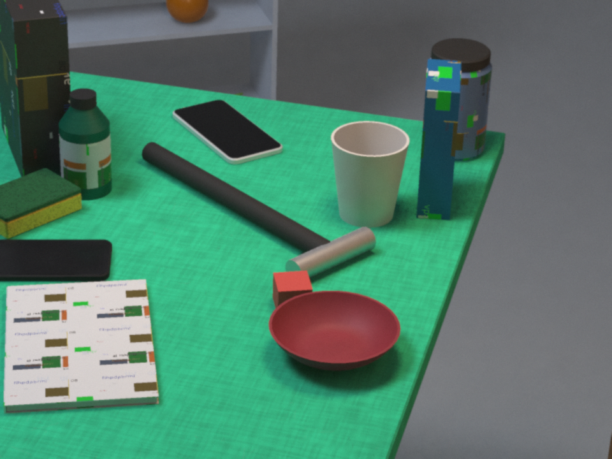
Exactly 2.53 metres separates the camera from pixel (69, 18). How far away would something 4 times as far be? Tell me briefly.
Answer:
That comes to 10.12 metres.
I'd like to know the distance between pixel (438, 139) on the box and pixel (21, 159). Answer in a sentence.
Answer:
The segment joining pixel (438, 139) on the box and pixel (21, 159) has a length of 0.38 metres.
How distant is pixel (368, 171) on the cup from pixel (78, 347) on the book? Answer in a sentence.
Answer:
The straight-line distance between pixel (78, 347) on the book and pixel (368, 171) on the cup is 0.31 metres.
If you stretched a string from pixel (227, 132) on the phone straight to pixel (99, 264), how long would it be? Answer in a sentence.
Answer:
The segment joining pixel (227, 132) on the phone and pixel (99, 264) has a length of 0.27 metres.
